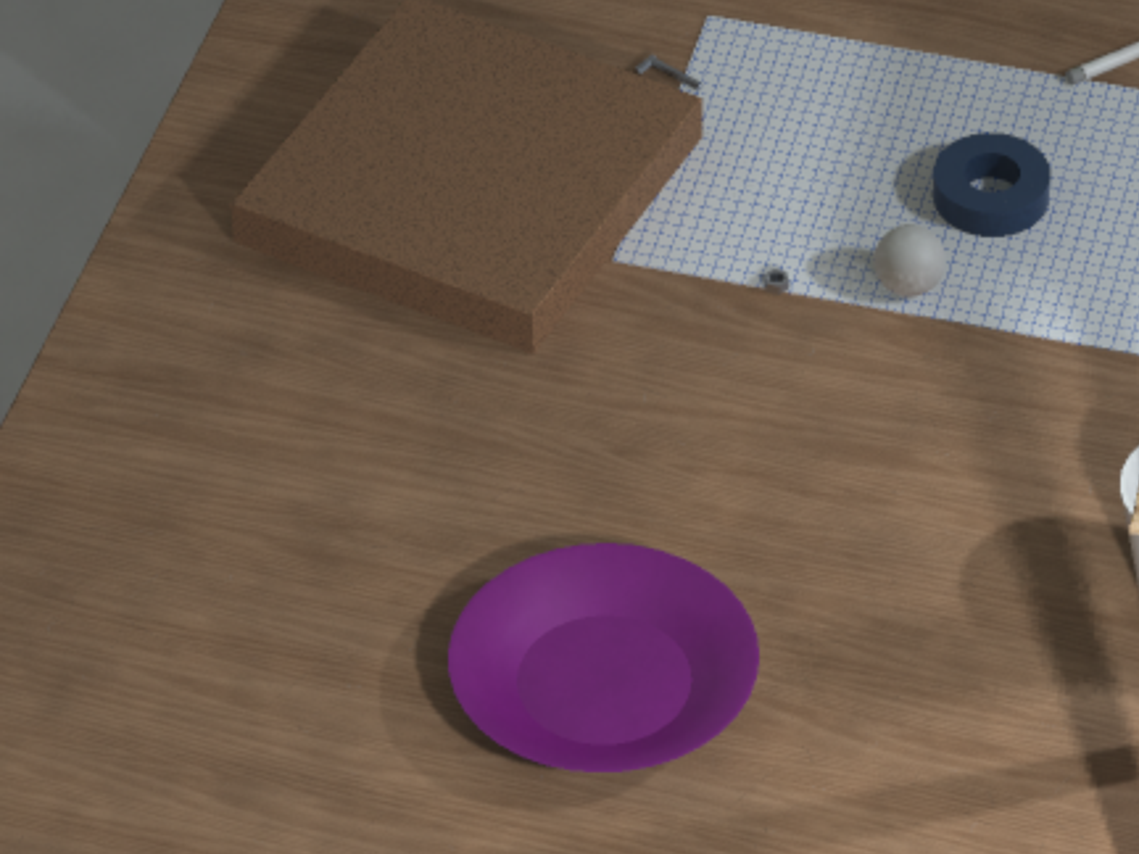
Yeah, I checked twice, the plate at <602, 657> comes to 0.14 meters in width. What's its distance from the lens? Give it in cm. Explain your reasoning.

Real size = 14.0 cm (from the question)
Edges: (449, 657), (758, 657)
Size in pixels = 758 − 449 = 309 px
Focal length ≈ 6150 px
Depth = focal length × real size ÷ size in pixels = 6150 × 14.0 ÷ 309 = 278.6 cm
